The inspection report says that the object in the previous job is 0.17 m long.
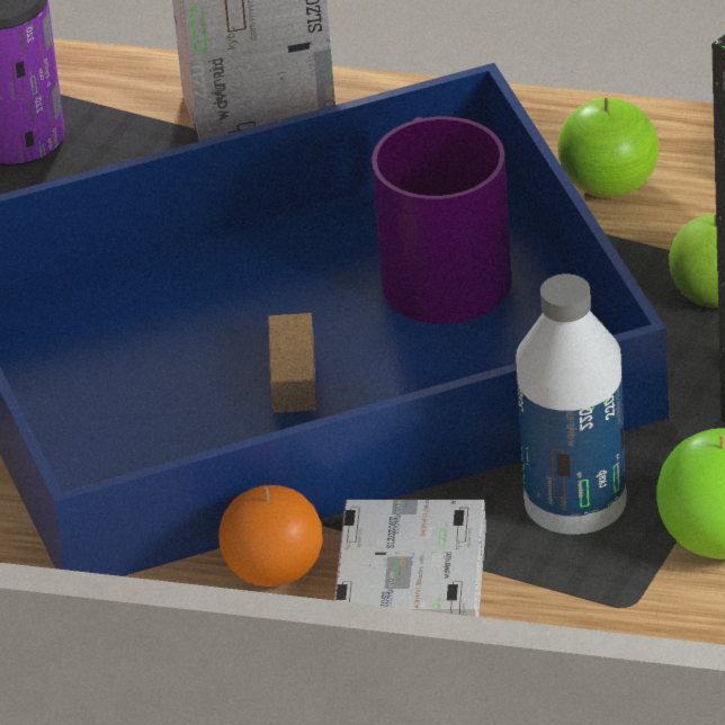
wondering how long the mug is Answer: Estimated 0.13 m.
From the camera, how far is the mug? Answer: Roughly 3.43 m from the viewpoint.
